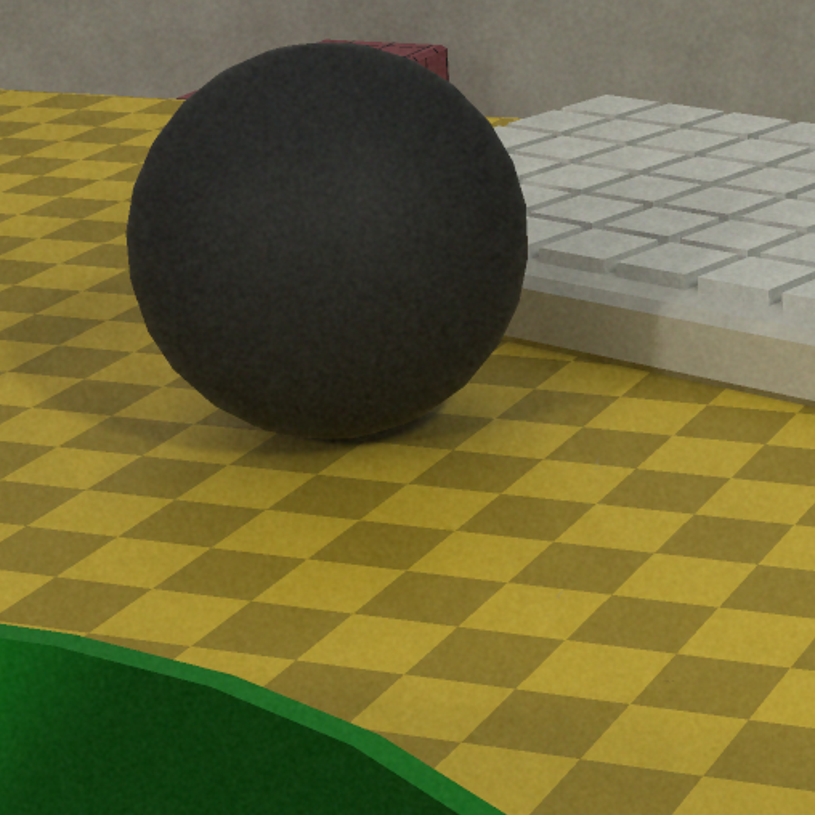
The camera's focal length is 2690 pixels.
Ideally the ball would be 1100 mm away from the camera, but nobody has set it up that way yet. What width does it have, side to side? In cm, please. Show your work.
Depth ≈ 44.0 cm
Opposite edges: (127, 240), (527, 240)
Apparent size = 527 - 127 = 400 px
Real size = depth × apparent size / focal length = 44.0 × 400 / 2690 = 6.5 cm
